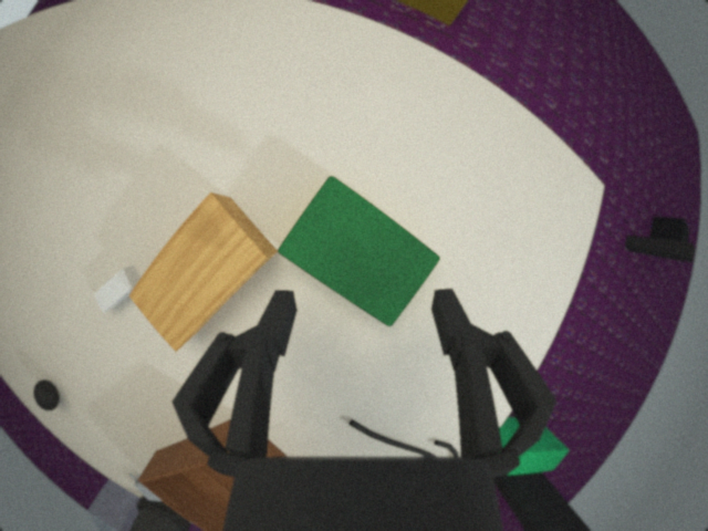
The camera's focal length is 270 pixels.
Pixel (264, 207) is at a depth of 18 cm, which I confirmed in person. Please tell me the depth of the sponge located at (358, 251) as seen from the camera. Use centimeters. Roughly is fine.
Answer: 16
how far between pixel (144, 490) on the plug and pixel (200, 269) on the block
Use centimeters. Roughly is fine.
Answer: 35
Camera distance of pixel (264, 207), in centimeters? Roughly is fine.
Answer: 18
